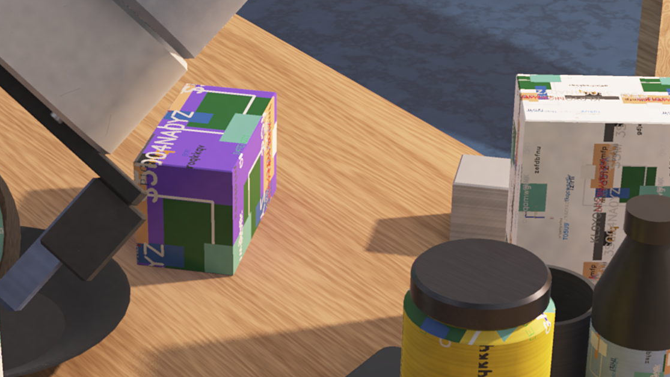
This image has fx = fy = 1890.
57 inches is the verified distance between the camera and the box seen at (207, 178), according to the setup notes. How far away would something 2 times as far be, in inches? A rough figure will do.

That would be 114 inches.

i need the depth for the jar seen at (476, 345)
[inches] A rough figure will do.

43 inches.

